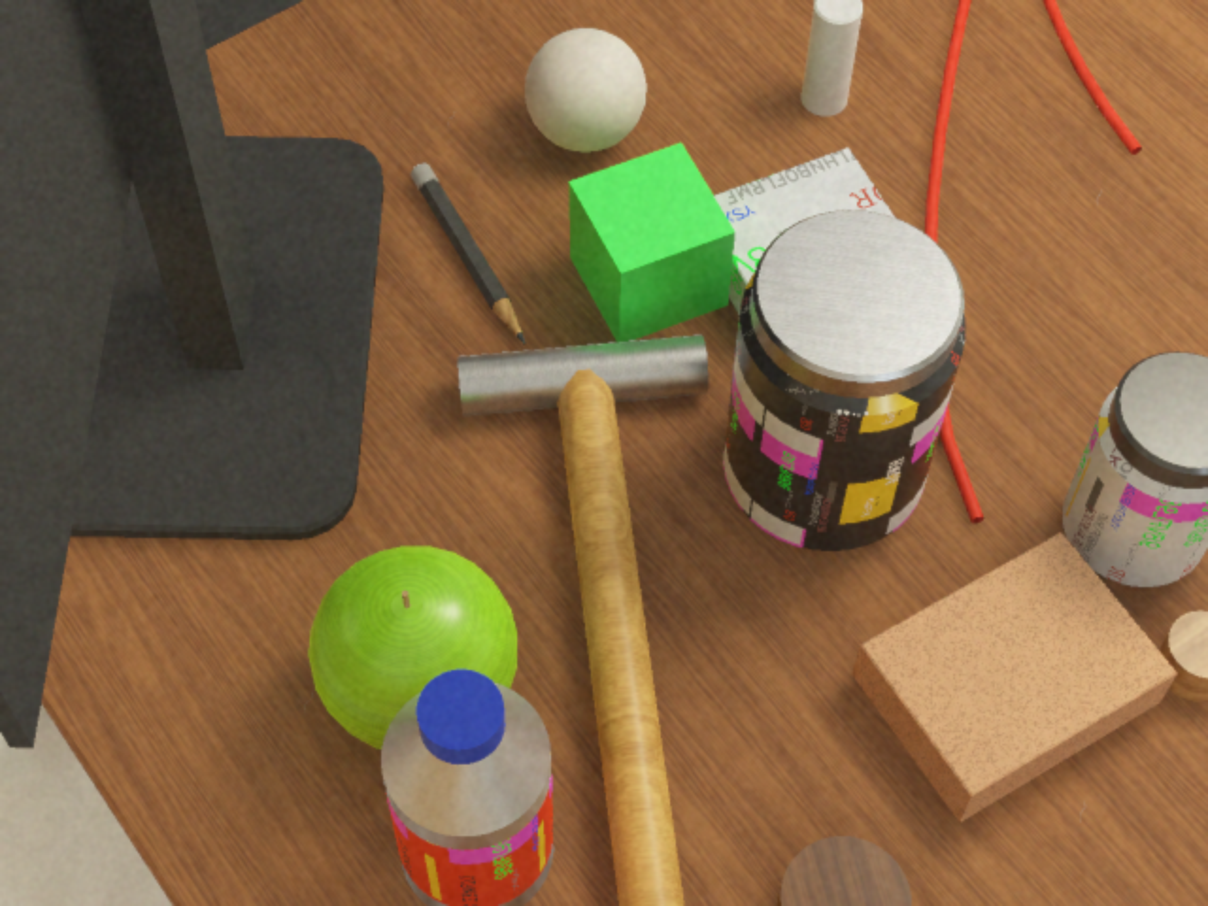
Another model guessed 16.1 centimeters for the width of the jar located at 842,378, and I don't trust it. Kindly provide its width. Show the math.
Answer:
Depth ≈ 80.3 cm
Edge pixels: (734, 353), (946, 407)
Apparent size = √((946 - 734)² + (407 - 353)²) = 219 px
Focal length ≈ 2020 px
Physical size = depth × apparent size / focal length = 80.3 × 219 / 2020 = 8.7 cm
